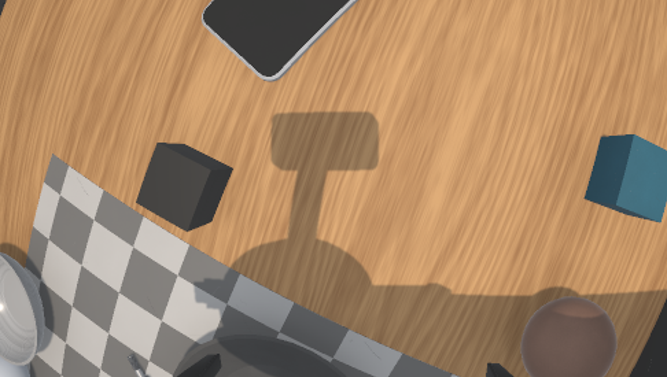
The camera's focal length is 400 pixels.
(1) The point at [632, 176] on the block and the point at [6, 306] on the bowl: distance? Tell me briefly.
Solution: About 52.5 centimeters.
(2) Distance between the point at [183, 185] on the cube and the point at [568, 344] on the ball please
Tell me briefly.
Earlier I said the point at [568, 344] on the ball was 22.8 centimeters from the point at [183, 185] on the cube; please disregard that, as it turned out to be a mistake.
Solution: About 24.5 centimeters, straight-line.
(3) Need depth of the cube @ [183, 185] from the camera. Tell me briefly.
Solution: It's roughly 22.7 centimeters from the lens.
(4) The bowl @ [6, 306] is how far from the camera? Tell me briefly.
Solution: 29 centimeters.
